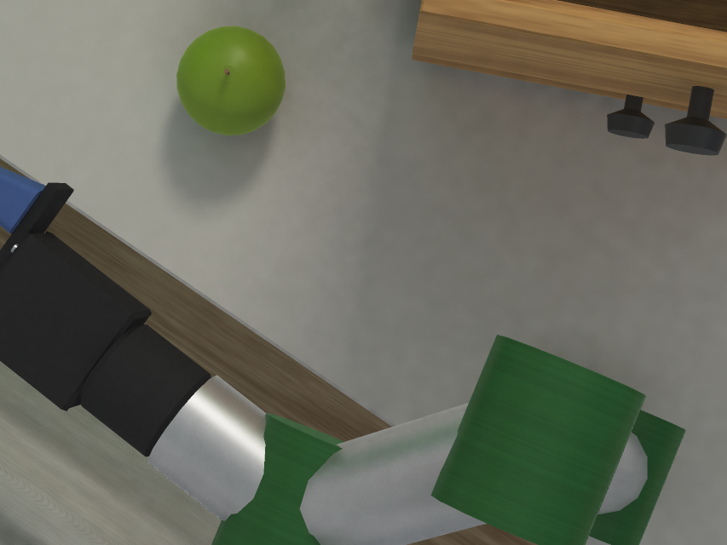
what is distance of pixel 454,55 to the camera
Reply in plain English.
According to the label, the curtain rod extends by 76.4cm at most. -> I'd estimate 87.7cm.
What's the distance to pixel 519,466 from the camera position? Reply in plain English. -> Looks like 73.6cm.
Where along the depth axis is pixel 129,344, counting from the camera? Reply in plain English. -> Roughly 84cm.
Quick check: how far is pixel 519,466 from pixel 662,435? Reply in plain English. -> Looks like 27cm.
